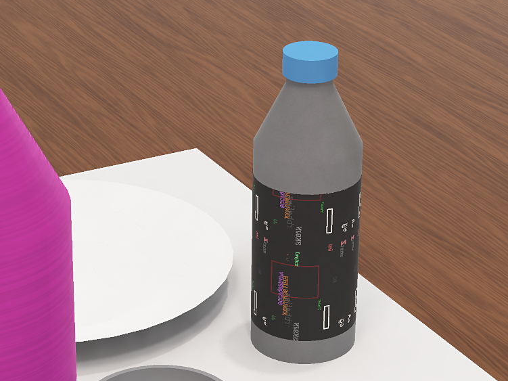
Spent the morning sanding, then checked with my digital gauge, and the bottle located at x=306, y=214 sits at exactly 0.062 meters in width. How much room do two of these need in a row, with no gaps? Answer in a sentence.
That comes to 0.124 meters.
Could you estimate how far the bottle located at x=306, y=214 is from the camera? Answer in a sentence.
The camera is 1.059 meters from the bottle located at x=306, y=214.
